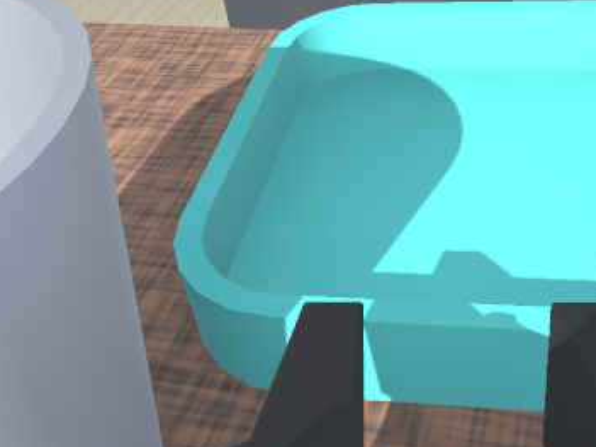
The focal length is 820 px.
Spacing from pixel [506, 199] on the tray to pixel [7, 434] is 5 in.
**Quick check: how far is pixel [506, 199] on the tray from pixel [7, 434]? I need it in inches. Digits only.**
5

